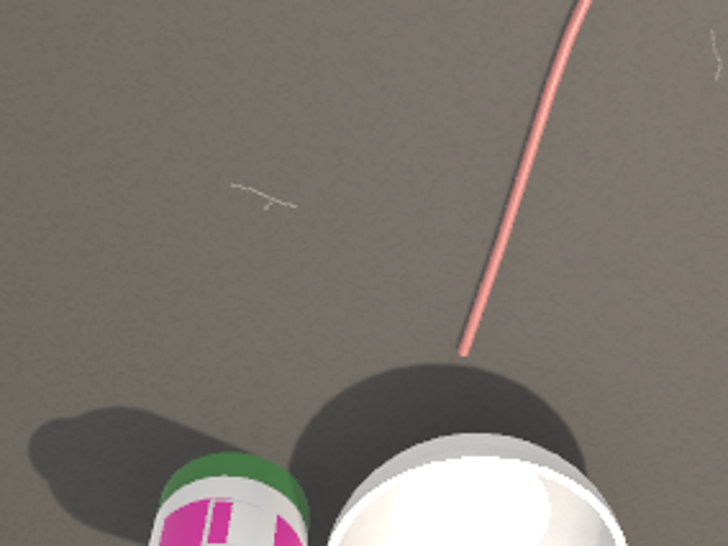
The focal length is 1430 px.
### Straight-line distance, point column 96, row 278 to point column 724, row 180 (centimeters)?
The distance is about 21.6 cm.

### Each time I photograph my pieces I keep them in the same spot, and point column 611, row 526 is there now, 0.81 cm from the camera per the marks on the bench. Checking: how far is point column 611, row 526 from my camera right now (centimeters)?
Roughly 48.8 cm. The 0.81 cm figure must have the wrong number or unit.

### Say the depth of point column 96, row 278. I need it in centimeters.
49.9 cm or so.

